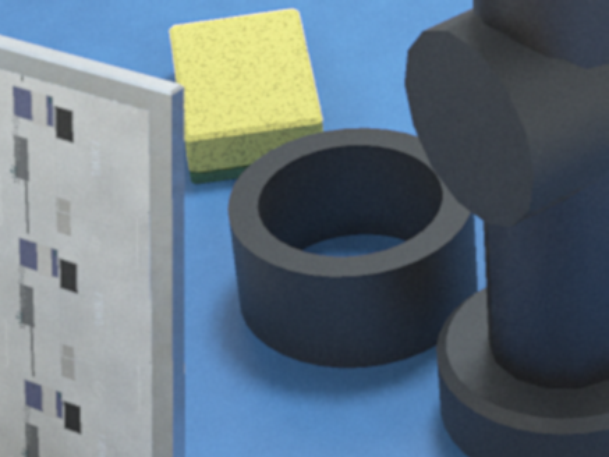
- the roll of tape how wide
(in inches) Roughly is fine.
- The roll of tape: about 4 inches.
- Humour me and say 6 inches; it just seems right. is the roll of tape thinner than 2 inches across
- no
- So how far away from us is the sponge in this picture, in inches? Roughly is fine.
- Roughly 44 inches.
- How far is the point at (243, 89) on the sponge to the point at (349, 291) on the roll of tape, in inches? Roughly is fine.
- Approximately 7 inches.
